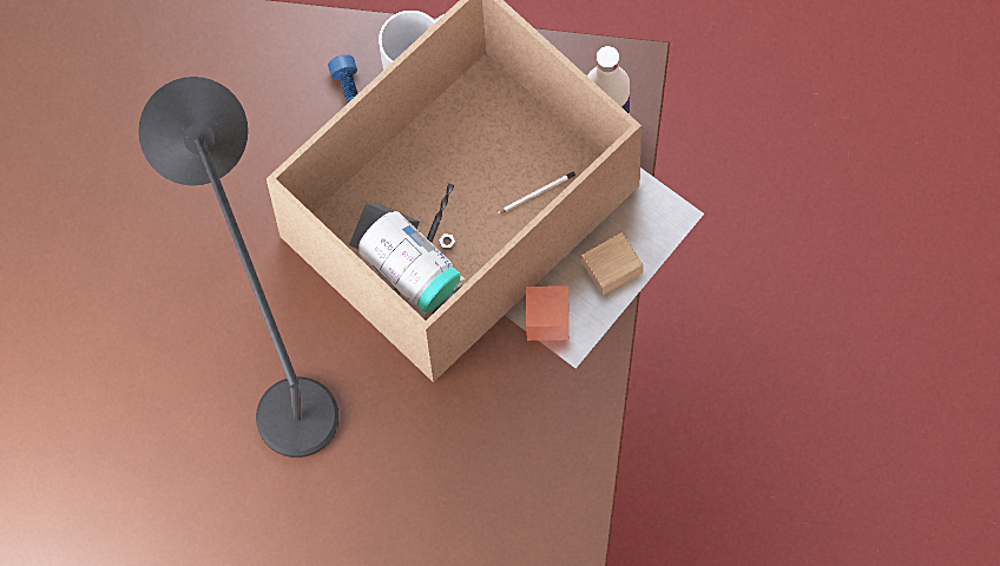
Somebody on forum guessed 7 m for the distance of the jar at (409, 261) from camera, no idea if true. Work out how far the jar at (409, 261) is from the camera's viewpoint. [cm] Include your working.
Real size ≈ 7.4 cm
Opposite edges: (389, 282), (428, 241)
Apparent size = √((428 − 389)² + (282 − 241)²) = 57 px
Focal length ≈ 3630 px
Distance = focal length × real size / apparent size = 3630 × 7.4 / 57 = 471.3 cm
